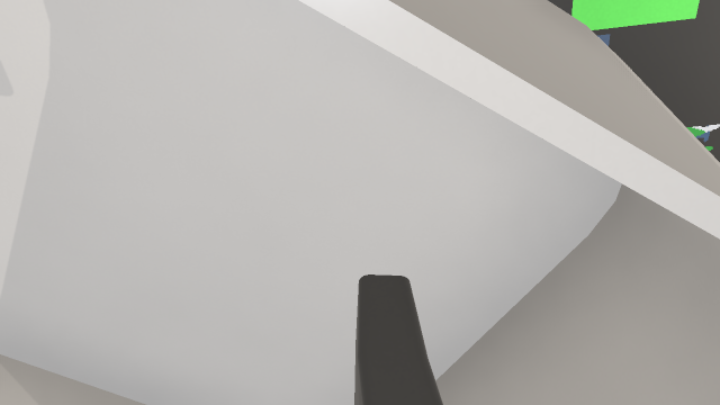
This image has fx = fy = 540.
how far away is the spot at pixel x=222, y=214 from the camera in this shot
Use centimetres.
roughly 16.4 centimetres
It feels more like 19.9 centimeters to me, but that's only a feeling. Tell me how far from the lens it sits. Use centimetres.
roughly 16.4 centimetres
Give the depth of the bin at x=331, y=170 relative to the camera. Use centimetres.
roughly 15.3 centimetres
